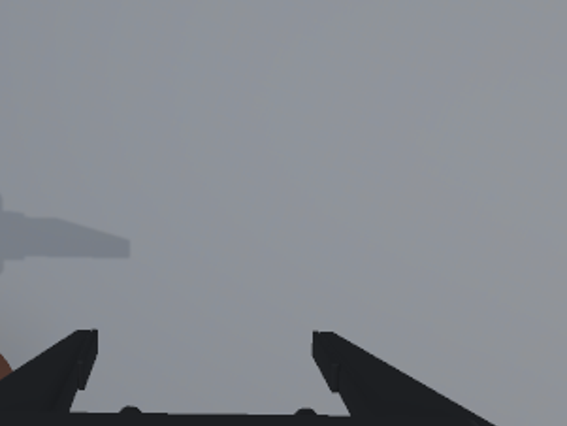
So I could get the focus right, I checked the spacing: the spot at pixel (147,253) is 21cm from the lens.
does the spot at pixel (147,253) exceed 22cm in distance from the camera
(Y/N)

N

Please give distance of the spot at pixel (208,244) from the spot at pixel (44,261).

8cm

